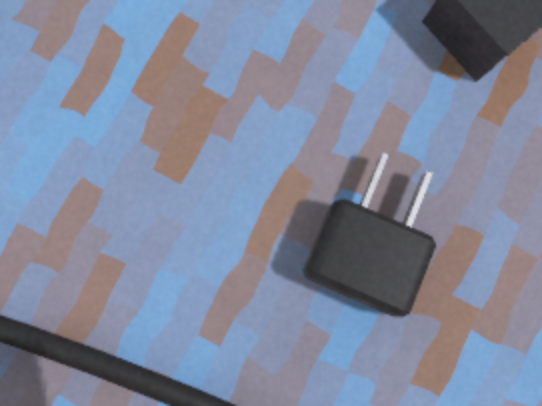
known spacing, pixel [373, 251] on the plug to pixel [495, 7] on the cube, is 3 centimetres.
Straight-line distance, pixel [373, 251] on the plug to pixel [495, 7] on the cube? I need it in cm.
The answer is 3 centimeters.

